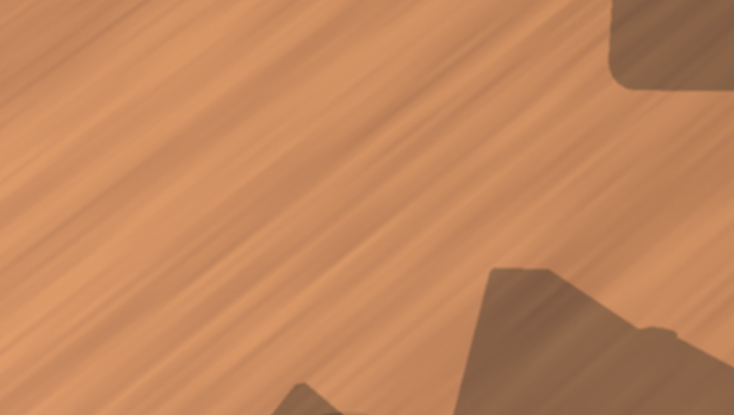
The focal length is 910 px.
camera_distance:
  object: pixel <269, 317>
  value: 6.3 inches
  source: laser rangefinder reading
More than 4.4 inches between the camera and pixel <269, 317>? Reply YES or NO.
YES.
